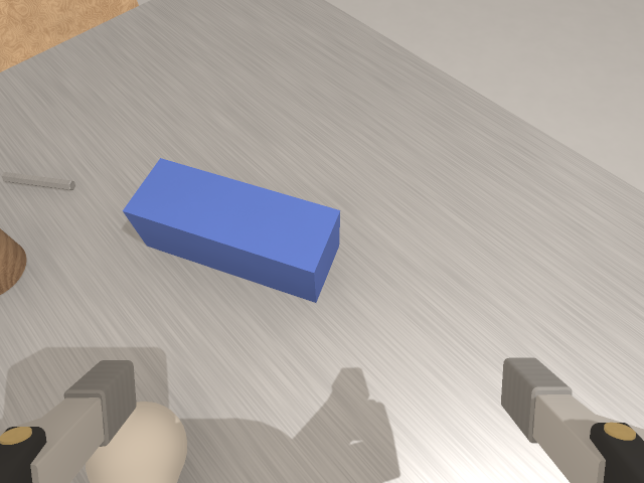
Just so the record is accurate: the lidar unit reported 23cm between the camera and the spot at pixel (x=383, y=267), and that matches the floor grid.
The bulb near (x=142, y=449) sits 16cm from the camera.
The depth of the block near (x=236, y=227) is 20cm.
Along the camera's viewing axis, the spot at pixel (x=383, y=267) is 23cm out.
